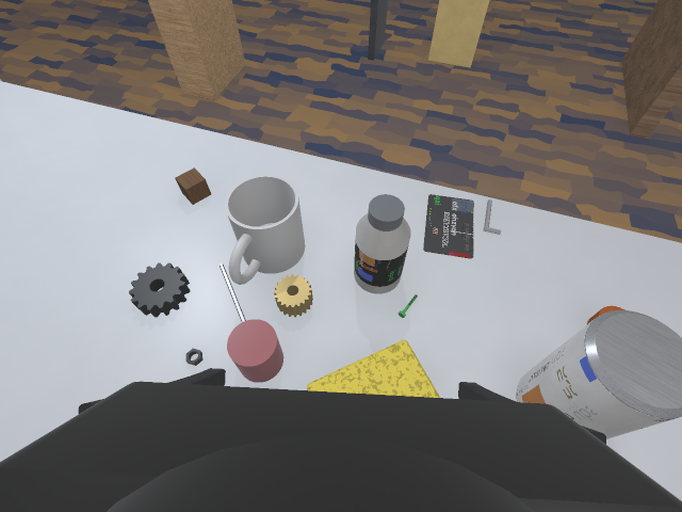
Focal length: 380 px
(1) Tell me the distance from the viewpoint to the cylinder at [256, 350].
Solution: Around 0.313 m
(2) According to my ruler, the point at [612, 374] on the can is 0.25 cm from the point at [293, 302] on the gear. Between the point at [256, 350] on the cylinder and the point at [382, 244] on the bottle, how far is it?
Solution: Around 0.136 m
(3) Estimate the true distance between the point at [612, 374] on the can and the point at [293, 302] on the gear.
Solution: It looks closer to 0.247 m, so I'd double-check that 0.25 cm.
